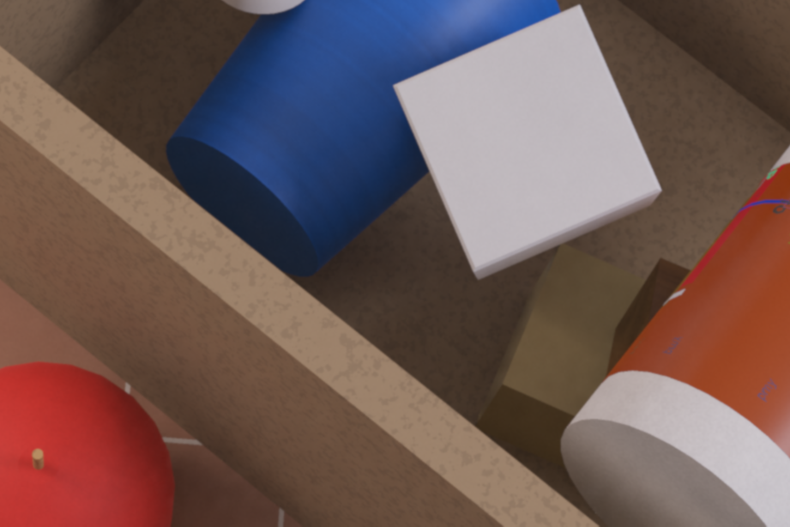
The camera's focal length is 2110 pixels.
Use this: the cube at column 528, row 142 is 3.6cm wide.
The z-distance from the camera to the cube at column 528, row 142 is 37.2cm.
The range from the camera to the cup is 40.5cm.
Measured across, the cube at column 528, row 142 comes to 3.6cm.
